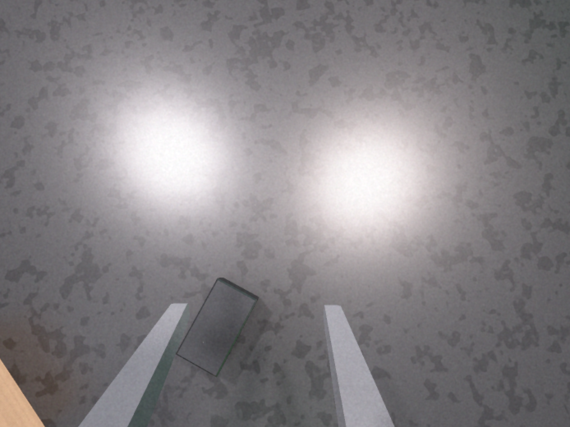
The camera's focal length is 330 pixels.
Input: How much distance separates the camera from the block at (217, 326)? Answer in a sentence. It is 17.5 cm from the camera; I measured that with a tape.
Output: Seen from the camera, the block at (217, 326) lies at a depth of 17.5 cm.
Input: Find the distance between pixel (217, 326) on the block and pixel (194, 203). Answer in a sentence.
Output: Taking depth into account, pixel (217, 326) on the block and pixel (194, 203) are 7.6 cm apart.
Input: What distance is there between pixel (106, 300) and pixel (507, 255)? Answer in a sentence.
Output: Measured point to point, pixel (106, 300) and pixel (507, 255) are 24.4 cm apart.
